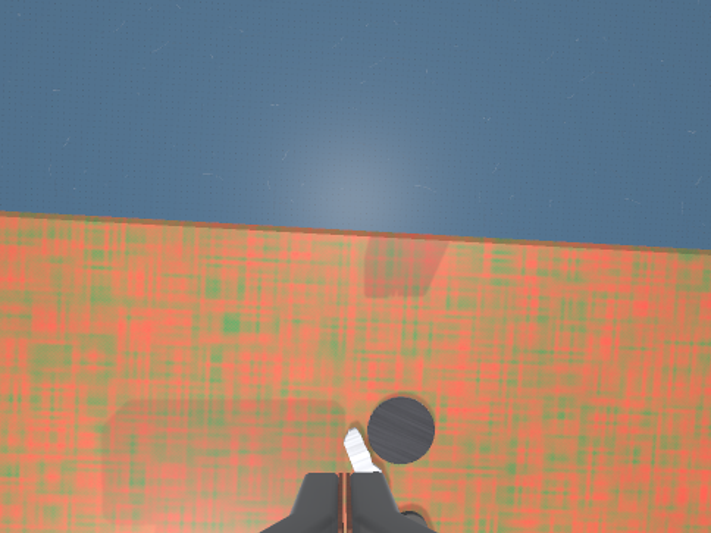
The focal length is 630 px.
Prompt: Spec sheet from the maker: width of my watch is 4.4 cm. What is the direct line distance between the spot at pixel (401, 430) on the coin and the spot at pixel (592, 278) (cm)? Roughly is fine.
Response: 8 cm.

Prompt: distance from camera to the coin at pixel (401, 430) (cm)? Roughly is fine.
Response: 21 cm.

